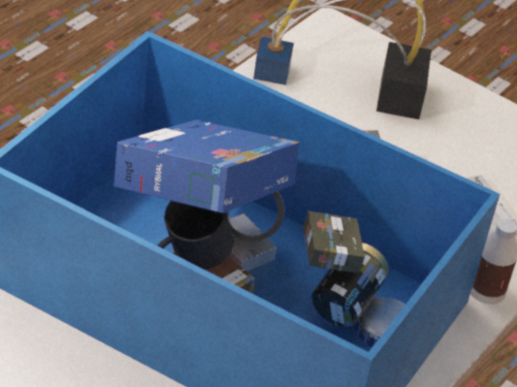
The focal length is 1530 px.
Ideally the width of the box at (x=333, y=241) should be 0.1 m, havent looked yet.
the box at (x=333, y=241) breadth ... 0.08 m
